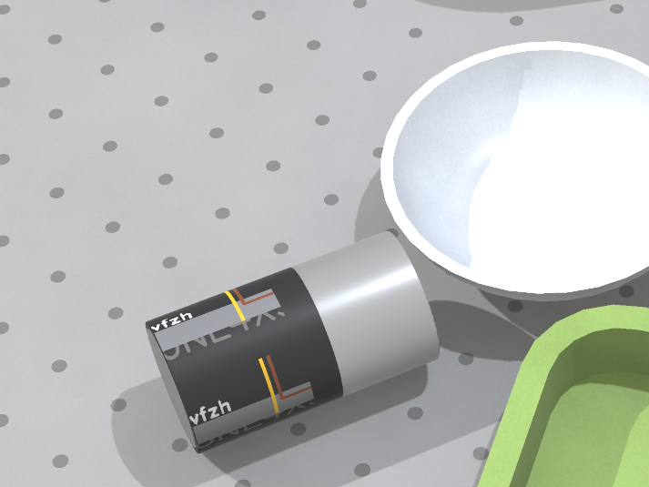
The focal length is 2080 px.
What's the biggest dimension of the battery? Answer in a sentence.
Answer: It's about 6.3 cm long.
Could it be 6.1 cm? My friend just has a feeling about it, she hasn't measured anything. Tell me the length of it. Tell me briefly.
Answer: Around 6.3 cm, longest side.
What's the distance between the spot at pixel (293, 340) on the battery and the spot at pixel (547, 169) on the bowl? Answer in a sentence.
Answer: I get 9.6 cm.
